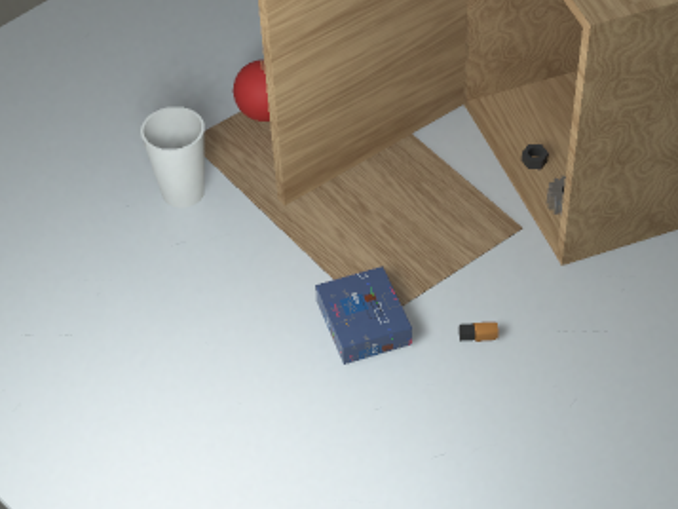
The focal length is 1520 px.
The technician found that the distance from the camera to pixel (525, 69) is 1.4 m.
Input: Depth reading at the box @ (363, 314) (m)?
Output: 1.23 m
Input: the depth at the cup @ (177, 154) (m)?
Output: 1.28 m
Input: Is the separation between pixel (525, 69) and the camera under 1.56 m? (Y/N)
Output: Y
